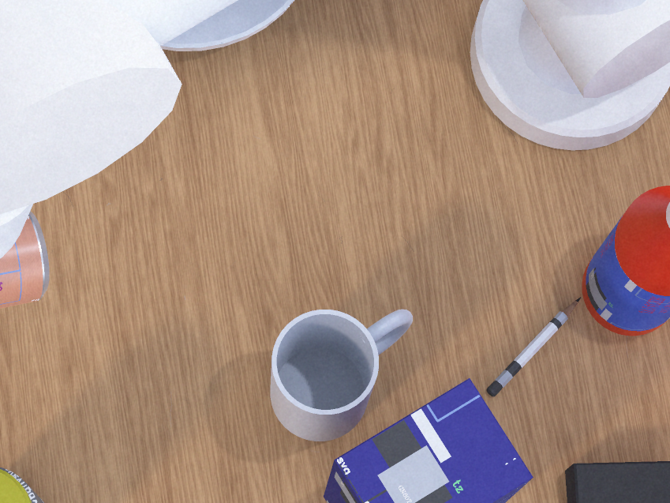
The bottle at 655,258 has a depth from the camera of 104.1 centimetres.
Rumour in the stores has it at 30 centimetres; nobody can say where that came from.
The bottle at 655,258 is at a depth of 104.1 centimetres.
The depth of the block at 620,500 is 111.3 centimetres.
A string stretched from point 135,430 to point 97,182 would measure 17.4 centimetres.
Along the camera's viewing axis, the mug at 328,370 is 115.8 centimetres out.
